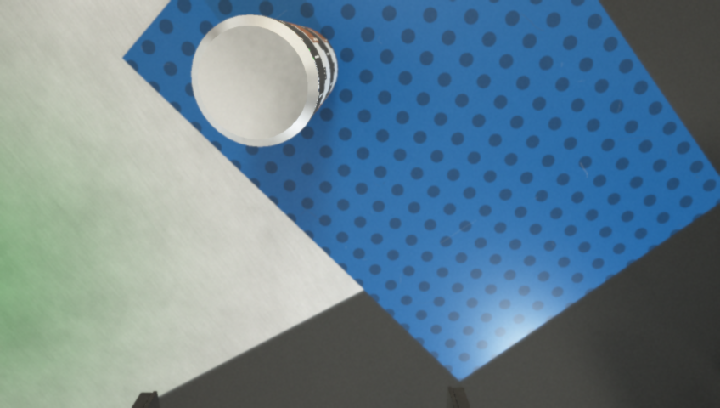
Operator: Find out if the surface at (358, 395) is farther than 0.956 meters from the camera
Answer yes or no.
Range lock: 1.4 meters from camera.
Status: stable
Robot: Yes.
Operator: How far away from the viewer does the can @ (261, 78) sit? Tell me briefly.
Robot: 0.184 meters from the camera.
